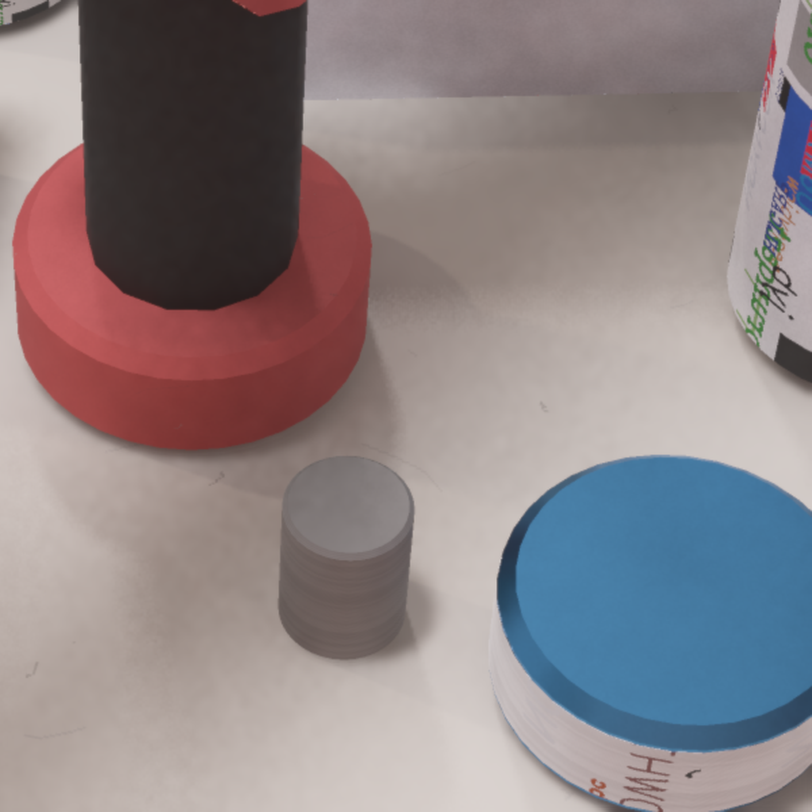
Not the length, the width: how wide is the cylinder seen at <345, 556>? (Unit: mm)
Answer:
30
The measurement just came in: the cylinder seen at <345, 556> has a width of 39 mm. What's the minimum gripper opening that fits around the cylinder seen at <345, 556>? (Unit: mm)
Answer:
39
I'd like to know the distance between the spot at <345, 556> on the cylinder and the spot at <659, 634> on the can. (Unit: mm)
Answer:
96
